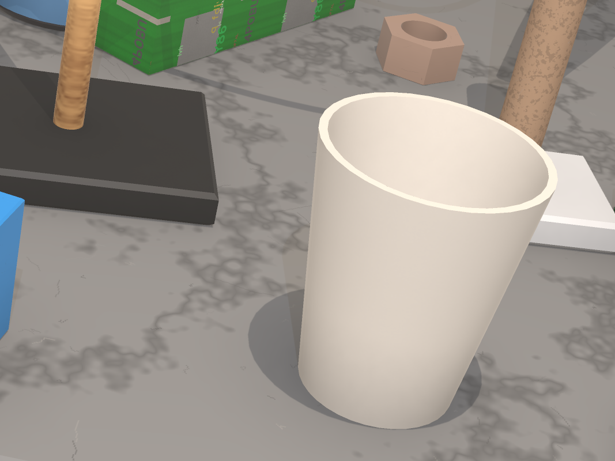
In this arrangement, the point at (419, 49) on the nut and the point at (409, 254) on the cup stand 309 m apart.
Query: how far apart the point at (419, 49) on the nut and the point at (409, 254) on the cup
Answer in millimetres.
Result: 309 m can't be right. It looks like about 309 mm.
